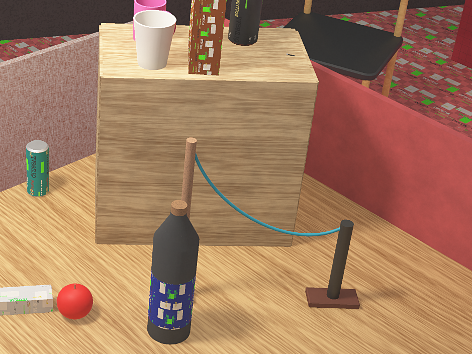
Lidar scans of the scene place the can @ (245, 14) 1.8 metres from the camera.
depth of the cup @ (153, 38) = 1.69 metres
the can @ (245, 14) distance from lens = 1.8 metres
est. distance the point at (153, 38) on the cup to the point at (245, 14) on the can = 0.21 metres
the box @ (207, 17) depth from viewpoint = 1.67 metres
